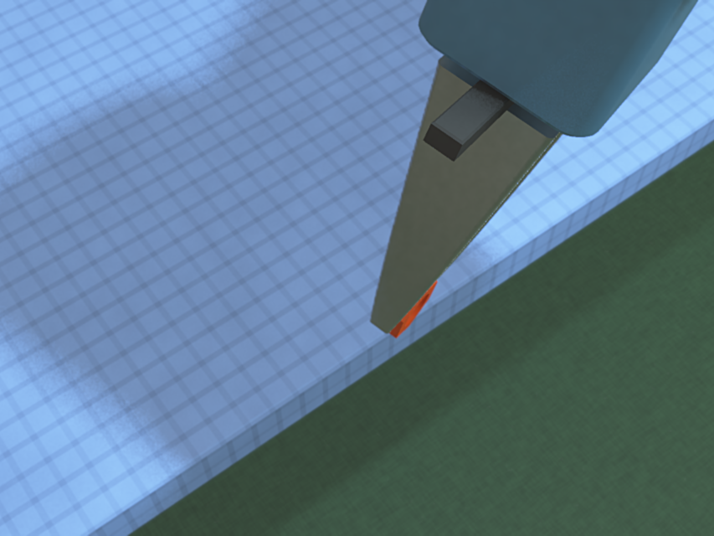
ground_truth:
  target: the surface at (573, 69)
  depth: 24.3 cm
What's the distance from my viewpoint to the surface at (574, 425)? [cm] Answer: 151.4
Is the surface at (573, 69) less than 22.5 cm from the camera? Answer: No.
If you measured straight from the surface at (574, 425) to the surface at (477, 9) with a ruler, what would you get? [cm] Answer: 133.4
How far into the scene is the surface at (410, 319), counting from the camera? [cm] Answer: 37.1
